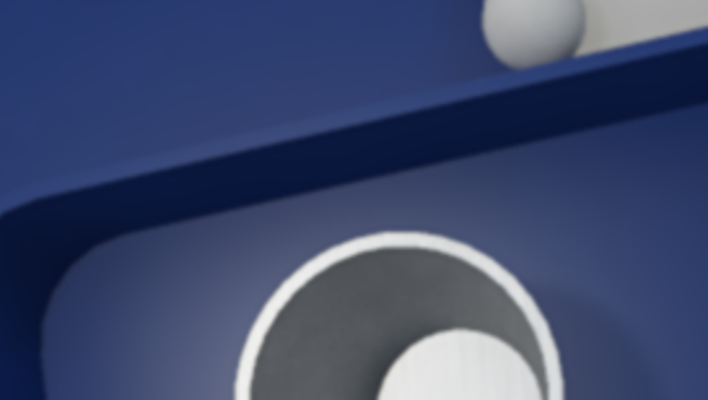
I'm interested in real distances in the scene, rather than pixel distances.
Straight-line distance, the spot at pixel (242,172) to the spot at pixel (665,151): 0.136 m.
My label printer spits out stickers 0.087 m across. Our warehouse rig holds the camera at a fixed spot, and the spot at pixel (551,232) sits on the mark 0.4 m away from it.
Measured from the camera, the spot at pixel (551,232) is 0.4 m away.
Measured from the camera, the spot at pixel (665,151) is 0.395 m away.
